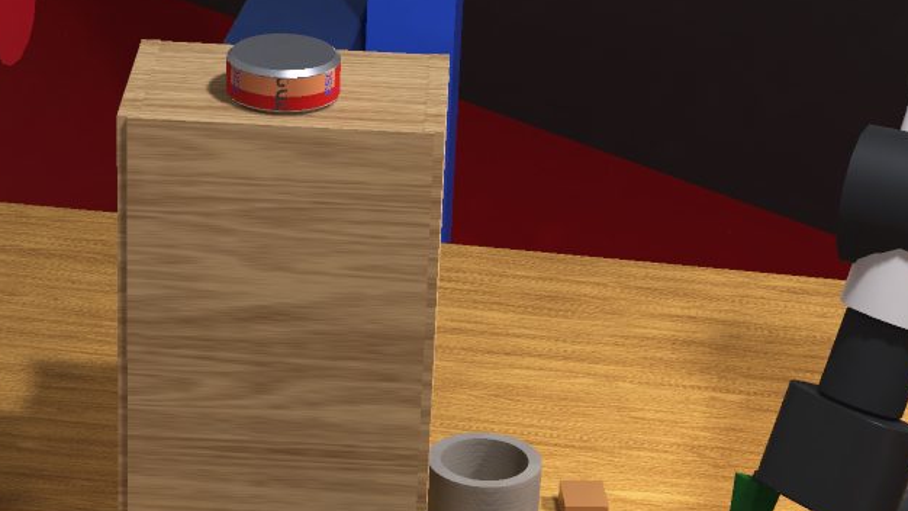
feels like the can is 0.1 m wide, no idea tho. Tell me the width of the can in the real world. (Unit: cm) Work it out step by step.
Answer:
Depth ≈ 219.6 cm
Edge pixels: (227, 74), (340, 74)
Size in the image = 340 - 227 = 113 px
Focal length ≈ 2990 px
Real size = depth · size in the image / focal length = 219.6 · 113 / 2990 = 8.3 cm
